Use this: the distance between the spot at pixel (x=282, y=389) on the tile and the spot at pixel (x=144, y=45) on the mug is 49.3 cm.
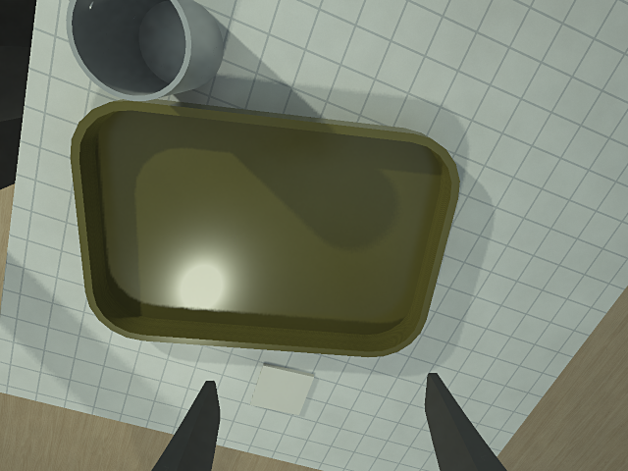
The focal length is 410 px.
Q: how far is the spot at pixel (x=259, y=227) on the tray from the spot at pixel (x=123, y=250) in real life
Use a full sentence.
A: Measured point to point, the spot at pixel (x=259, y=227) on the tray and the spot at pixel (x=123, y=250) are 18 cm apart.
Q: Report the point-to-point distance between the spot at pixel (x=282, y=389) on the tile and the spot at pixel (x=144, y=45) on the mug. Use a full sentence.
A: A string stretched from the spot at pixel (x=282, y=389) on the tile to the spot at pixel (x=144, y=45) on the mug would measure 49.3 cm.
